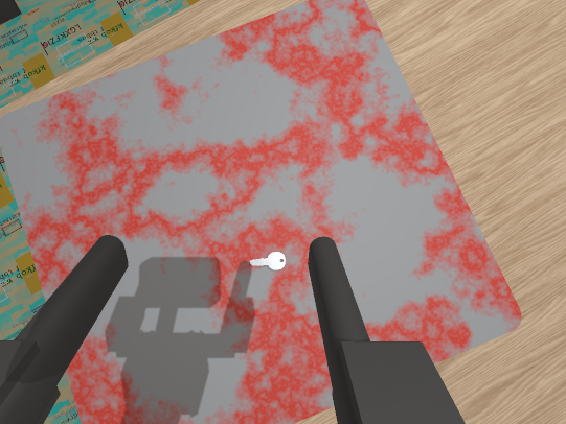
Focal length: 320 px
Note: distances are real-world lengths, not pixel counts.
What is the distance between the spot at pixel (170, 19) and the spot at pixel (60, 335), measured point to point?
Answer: Roughly 17 in
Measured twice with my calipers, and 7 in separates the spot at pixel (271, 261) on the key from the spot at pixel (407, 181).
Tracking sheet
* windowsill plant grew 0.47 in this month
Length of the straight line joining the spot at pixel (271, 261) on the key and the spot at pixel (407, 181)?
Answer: 7 in
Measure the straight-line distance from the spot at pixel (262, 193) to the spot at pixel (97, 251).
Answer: Roughly 10 in
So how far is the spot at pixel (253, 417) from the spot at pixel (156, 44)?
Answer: Roughly 17 in
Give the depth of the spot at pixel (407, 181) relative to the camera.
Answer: Roughly 15 in
